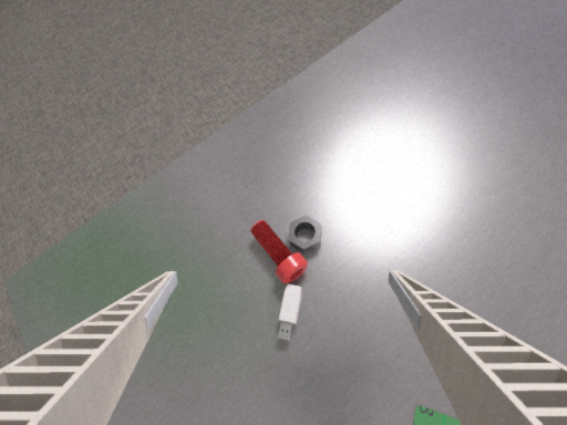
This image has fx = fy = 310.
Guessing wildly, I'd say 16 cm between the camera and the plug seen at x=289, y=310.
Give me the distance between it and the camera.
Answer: 23 cm
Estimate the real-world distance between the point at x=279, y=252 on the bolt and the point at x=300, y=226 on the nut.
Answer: 3 cm
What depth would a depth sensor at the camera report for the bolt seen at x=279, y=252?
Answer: 24 cm
